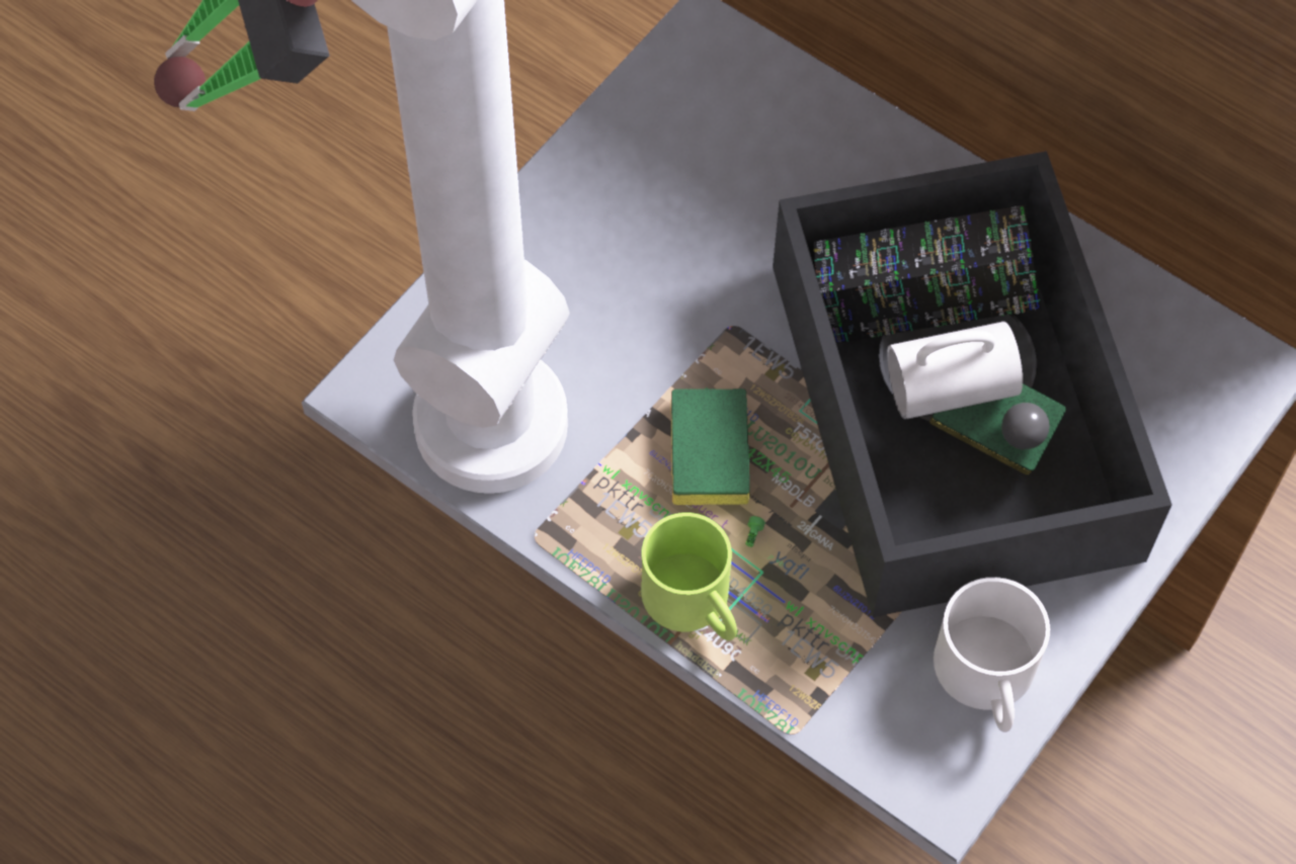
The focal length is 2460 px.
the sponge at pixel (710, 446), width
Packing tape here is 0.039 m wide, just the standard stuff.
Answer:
0.07 m or so.
